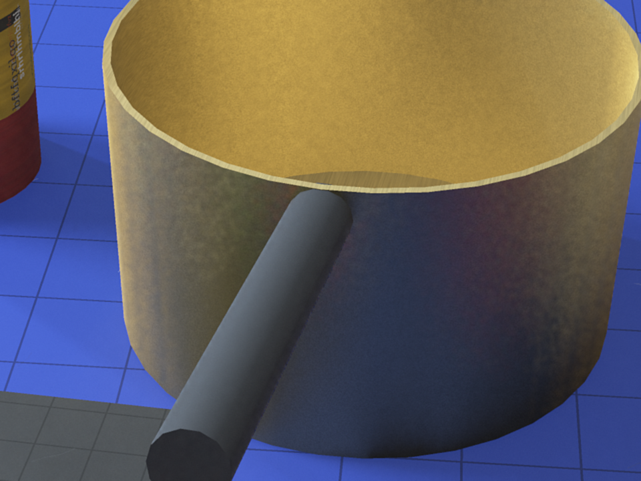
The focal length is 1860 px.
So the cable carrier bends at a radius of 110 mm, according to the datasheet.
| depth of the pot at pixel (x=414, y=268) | 623 mm |
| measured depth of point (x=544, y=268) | 646 mm |
